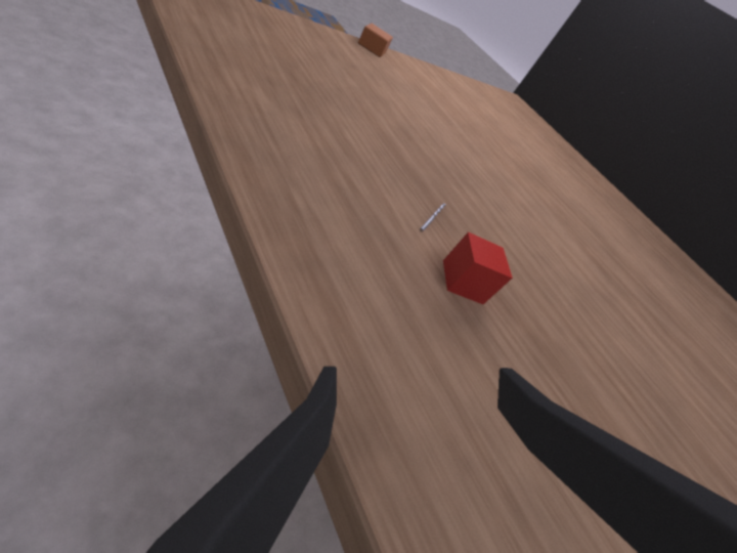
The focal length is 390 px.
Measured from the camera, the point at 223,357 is 92 cm away.
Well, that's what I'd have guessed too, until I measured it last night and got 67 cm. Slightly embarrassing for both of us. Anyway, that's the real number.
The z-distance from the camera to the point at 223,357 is 67 cm.
